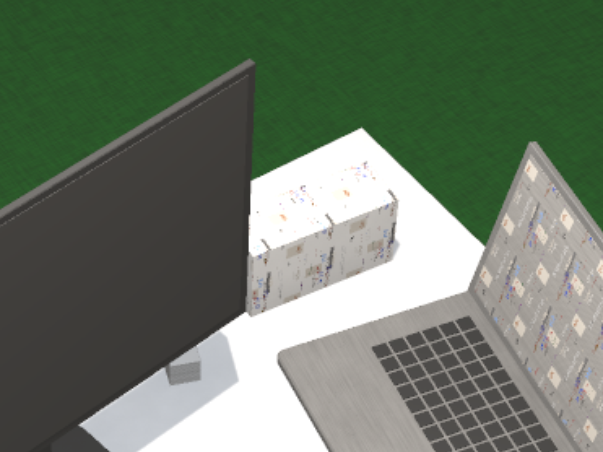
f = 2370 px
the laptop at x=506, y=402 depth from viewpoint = 7.7 feet
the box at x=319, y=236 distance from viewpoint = 7.8 feet
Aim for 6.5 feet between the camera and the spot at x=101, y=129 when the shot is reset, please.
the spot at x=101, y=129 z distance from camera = 12 feet
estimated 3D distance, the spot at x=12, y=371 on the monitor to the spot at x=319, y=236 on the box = 1.5 feet
